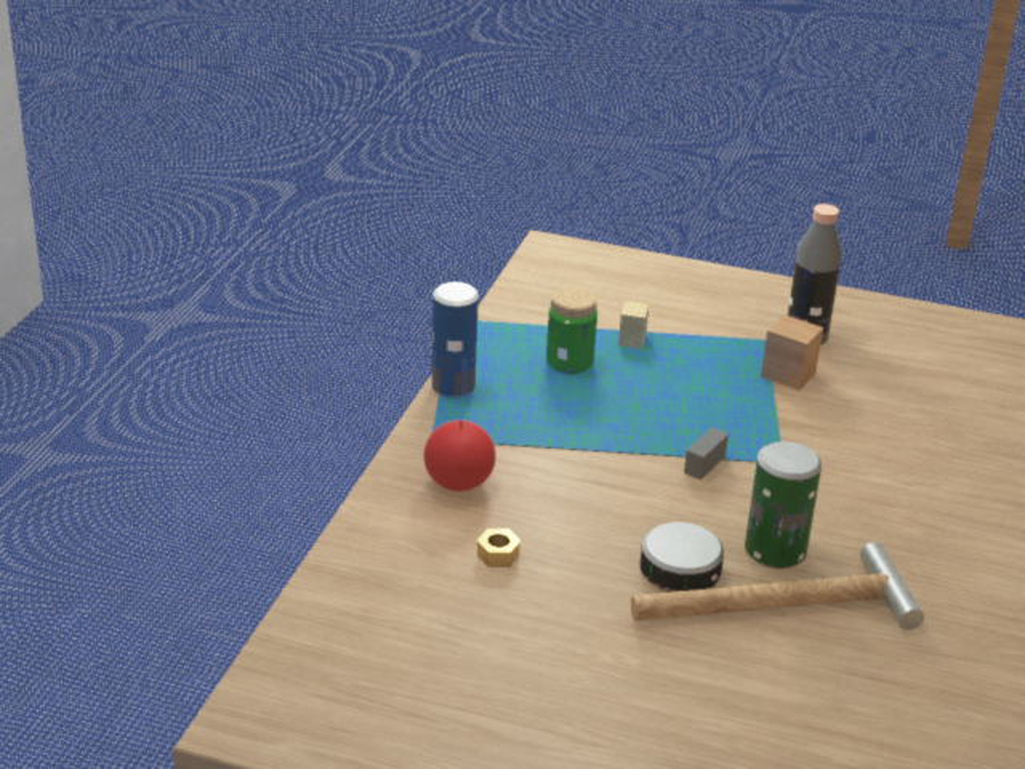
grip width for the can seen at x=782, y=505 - 0.06 metres
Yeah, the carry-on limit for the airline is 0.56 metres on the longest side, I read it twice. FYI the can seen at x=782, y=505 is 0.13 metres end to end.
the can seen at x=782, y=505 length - 0.13 metres
